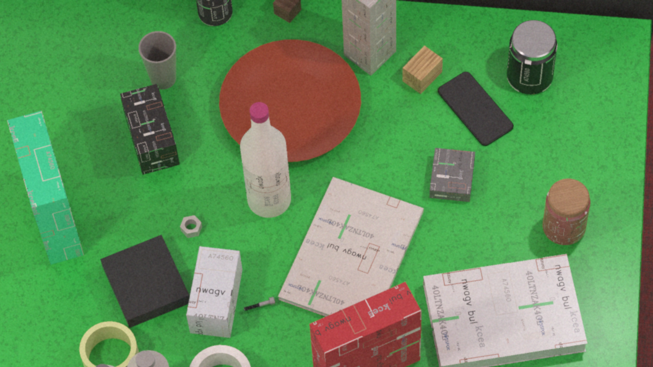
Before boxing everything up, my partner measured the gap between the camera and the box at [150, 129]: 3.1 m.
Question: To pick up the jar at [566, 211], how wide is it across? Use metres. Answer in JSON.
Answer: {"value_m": 0.06}

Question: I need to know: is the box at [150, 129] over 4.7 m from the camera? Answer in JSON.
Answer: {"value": false}

